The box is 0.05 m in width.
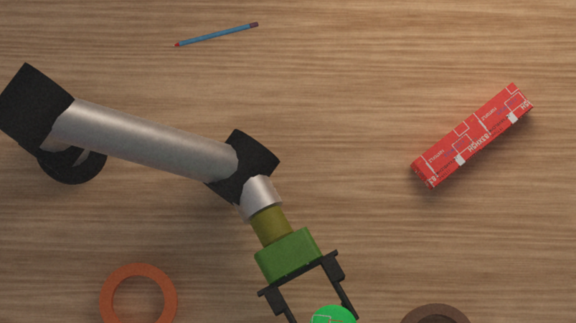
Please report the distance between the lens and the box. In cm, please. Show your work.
True span ~ 5.0 cm, as given
Edges: (461, 123), (481, 148)
Span in pixels = sqrt((481 - 461)**2 + (148 - 123)**2) = 32 px
Focal length ~ 1240 px
Distance from the camera = focal length * true span / span in pixels = 1240 * 5.0 / 32 = 193.8 cm
